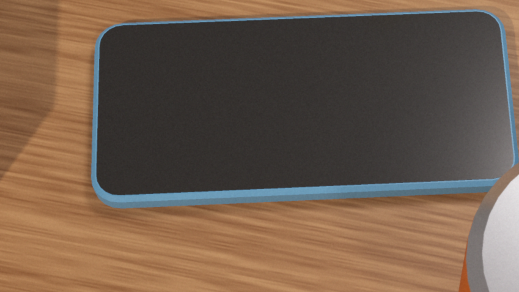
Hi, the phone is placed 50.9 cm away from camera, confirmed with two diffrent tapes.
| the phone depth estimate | 50.9 cm |
